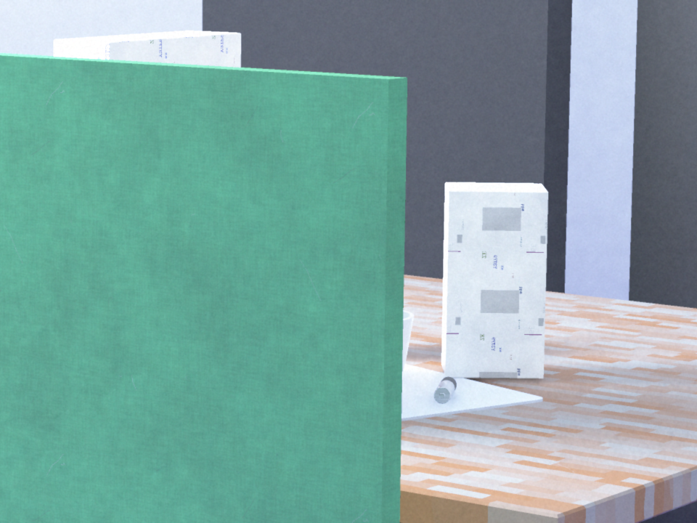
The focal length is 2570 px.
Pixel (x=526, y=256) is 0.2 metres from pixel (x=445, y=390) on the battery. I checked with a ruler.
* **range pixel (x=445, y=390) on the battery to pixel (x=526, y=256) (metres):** 0.2
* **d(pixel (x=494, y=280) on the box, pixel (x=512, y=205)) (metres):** 0.08
